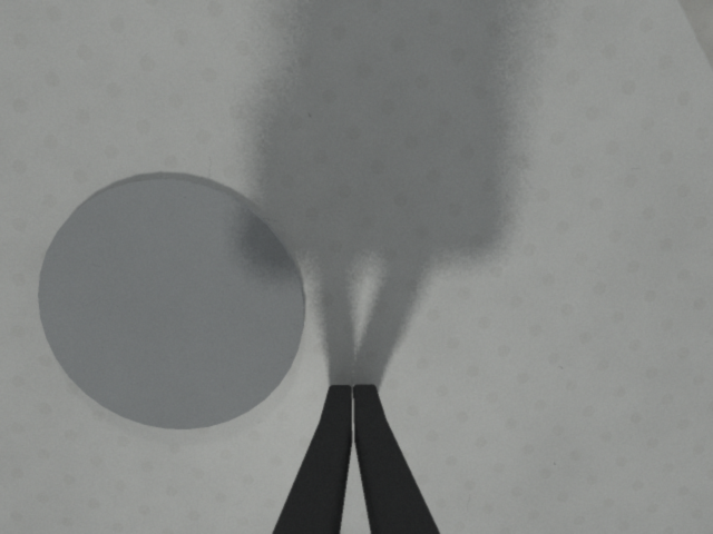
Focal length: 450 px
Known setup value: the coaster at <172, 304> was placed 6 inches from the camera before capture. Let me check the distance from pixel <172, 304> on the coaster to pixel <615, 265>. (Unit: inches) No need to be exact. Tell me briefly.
Straight line: 6 inches.
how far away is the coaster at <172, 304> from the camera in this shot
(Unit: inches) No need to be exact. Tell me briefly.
Depth: 6 inches.
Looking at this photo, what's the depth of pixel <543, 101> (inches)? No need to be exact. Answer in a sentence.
The depth is 6 inches.
